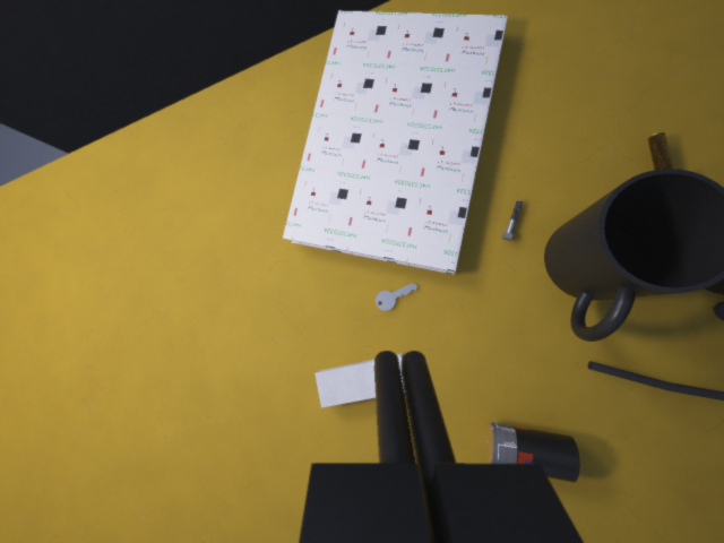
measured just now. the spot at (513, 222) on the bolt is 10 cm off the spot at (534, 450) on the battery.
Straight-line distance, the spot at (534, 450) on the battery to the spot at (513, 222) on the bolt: 10 cm.
